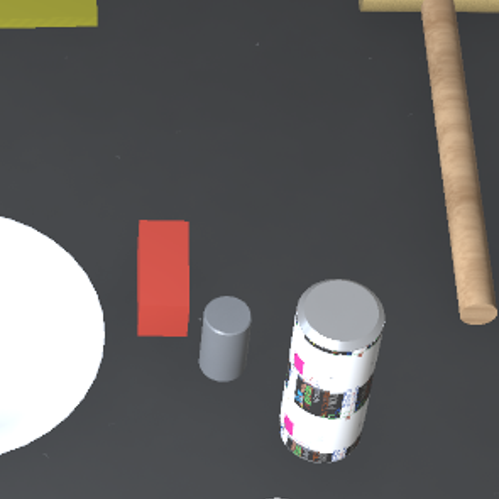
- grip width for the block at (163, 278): 0.03 m
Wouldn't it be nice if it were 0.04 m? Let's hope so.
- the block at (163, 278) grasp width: 0.03 m
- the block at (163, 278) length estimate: 0.08 m
